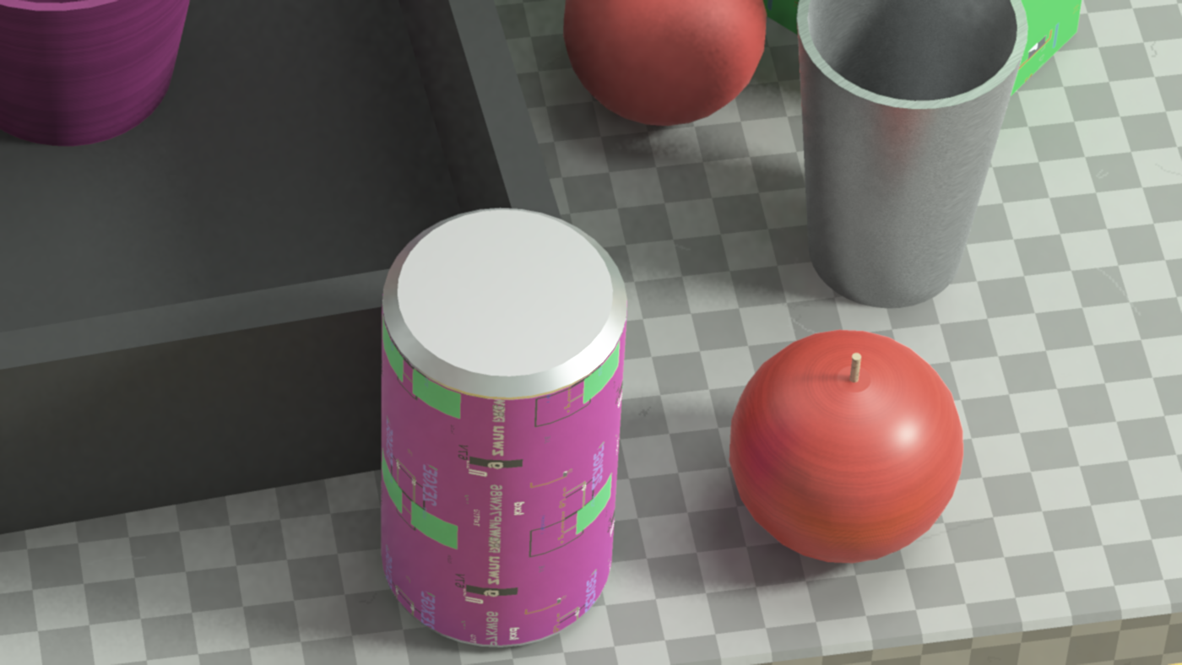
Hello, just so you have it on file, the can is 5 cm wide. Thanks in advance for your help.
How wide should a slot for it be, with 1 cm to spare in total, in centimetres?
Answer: 6 cm.
